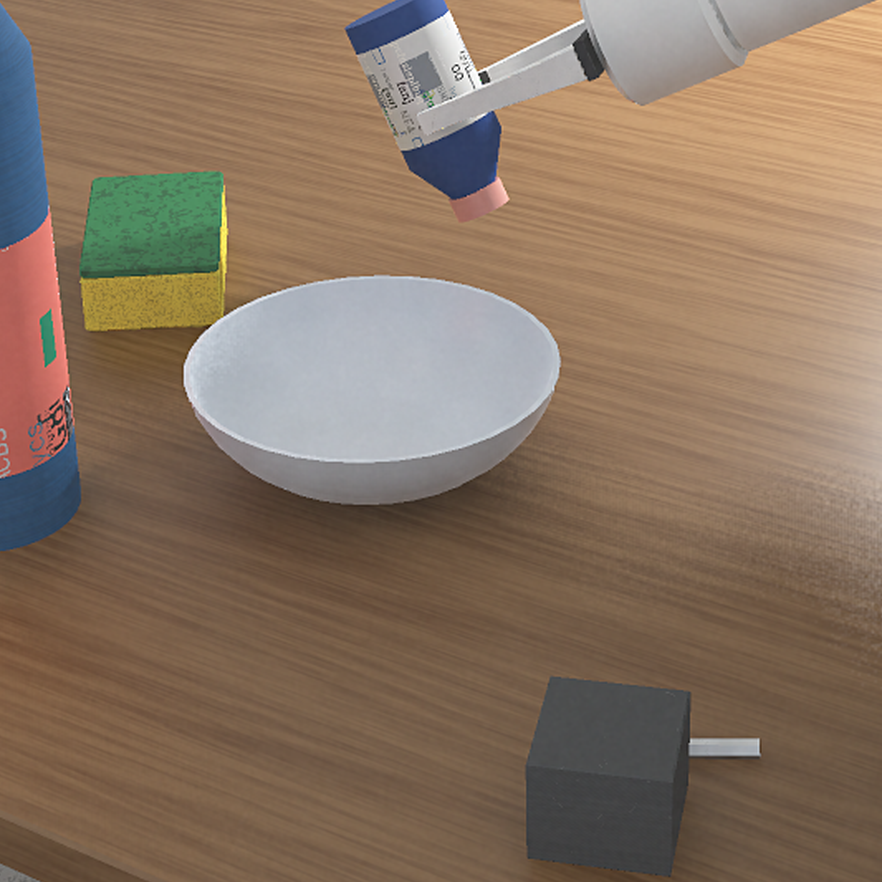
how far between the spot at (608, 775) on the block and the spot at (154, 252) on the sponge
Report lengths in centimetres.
Roughly 50.3 centimeters in a straight line.
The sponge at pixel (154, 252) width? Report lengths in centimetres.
Somewhere near 7.7 centimeters.
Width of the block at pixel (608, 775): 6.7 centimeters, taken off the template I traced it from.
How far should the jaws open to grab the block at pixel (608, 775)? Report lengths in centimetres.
6.7 centimeters
